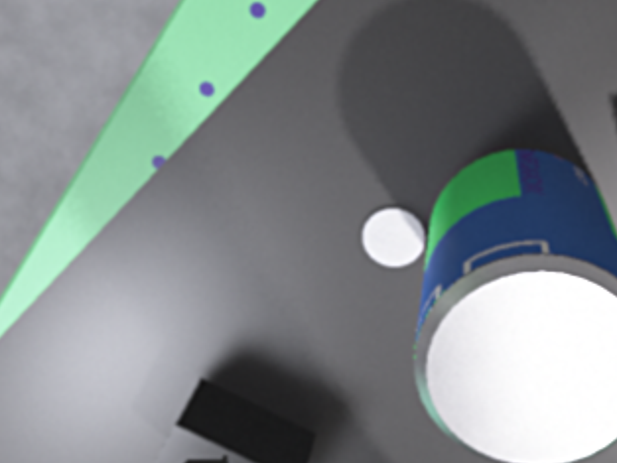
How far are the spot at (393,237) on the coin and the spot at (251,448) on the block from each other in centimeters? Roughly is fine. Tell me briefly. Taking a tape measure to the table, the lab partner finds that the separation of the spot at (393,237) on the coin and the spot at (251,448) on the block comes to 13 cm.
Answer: 13 cm
